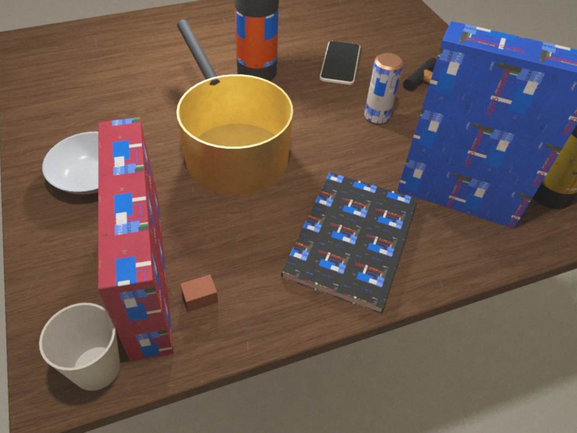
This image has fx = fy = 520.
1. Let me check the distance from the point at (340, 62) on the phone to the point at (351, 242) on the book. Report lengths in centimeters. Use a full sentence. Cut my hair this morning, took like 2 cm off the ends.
In the real scene, the point at (340, 62) on the phone and the point at (351, 242) on the book are separated by 52 cm, point to point.
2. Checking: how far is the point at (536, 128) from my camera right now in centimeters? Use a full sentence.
The camera sees the point at (536, 128) at a depth of 75 cm.
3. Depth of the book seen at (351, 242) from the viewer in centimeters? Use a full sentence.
The camera sees the book seen at (351, 242) at a depth of 84 cm.
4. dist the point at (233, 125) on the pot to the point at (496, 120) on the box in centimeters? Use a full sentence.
A string stretched from the point at (233, 125) on the pot to the point at (496, 120) on the box would measure 49 cm.
